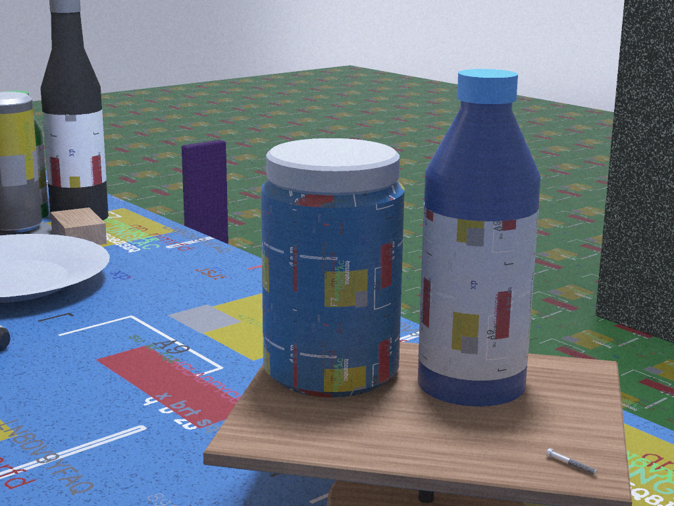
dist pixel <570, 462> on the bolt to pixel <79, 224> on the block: 25.6in
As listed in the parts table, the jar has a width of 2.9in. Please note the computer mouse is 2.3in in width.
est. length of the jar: 5.5in
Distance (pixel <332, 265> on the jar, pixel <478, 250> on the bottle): 2.9in
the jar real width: 2.9in
